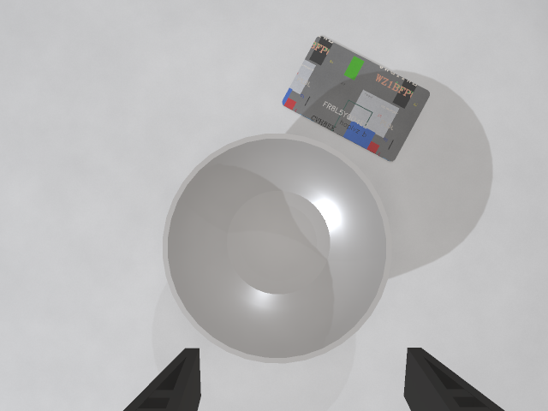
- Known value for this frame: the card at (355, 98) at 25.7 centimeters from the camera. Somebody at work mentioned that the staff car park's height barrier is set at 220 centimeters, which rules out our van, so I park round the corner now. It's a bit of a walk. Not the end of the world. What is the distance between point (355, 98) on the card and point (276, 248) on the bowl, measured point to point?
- ~11.4 centimeters
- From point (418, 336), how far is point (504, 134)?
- ~14.6 centimeters
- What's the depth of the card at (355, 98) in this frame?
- 25.7 centimeters
